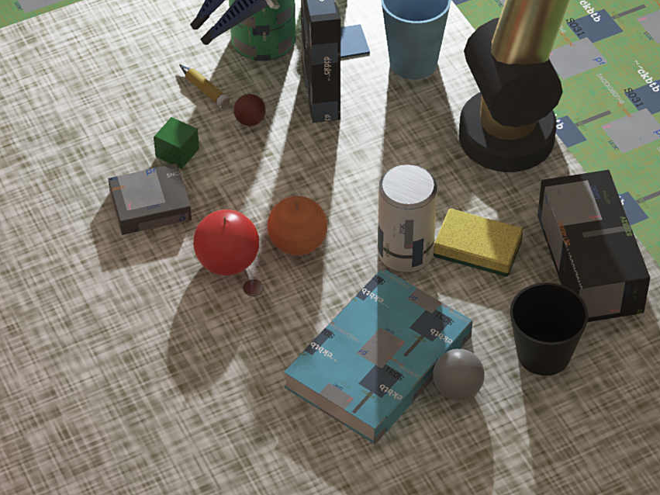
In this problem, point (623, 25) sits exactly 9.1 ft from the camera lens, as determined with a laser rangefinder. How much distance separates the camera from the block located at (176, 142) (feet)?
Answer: Approximately 6.2 ft.
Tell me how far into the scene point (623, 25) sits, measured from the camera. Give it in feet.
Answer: 9.1 ft.
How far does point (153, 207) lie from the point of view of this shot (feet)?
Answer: Approximately 6.1 ft.
